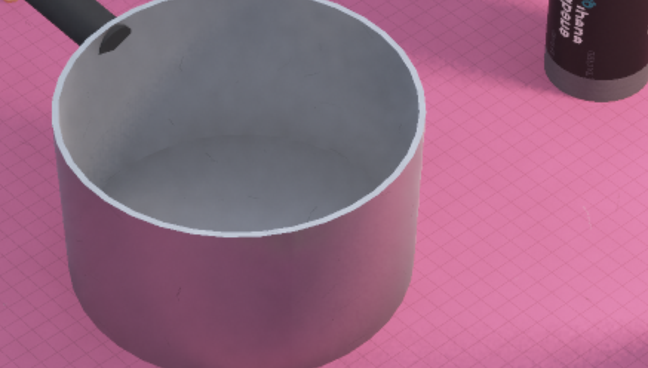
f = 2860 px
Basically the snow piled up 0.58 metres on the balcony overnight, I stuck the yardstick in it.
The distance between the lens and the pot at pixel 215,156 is 1.41 metres.
